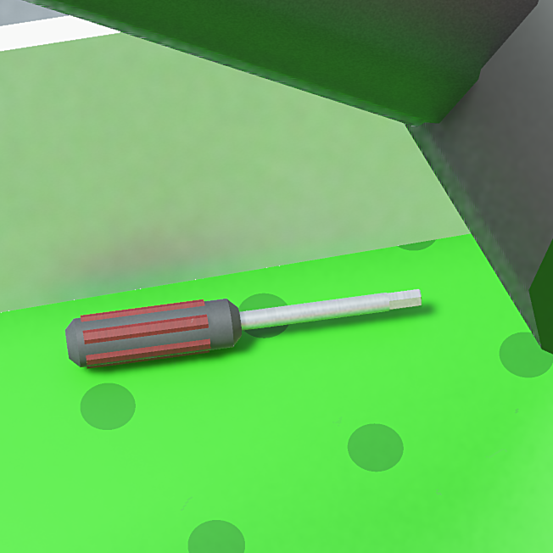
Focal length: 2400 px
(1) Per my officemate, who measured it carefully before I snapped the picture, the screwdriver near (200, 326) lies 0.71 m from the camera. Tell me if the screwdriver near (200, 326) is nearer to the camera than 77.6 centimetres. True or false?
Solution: true
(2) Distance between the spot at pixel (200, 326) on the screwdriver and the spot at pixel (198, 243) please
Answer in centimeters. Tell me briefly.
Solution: I get 2.7 centimetres.
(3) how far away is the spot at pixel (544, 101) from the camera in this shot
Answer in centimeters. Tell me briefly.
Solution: It's 32.3 centimetres away.
